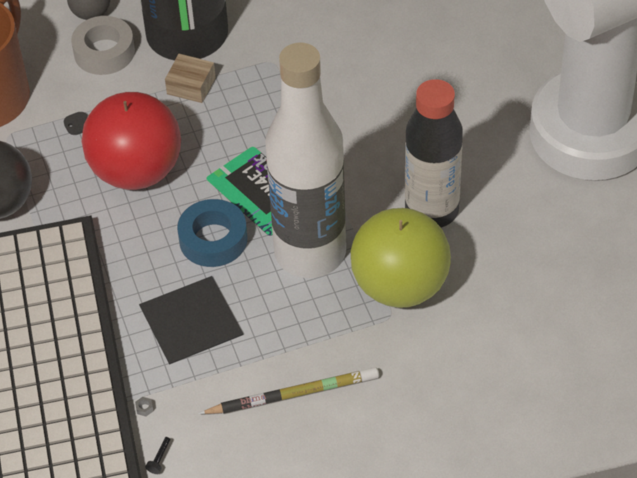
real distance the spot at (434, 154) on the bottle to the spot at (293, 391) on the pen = 0.22 meters
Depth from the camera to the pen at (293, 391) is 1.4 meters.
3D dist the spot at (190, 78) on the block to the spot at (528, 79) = 0.29 meters
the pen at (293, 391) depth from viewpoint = 1.4 meters
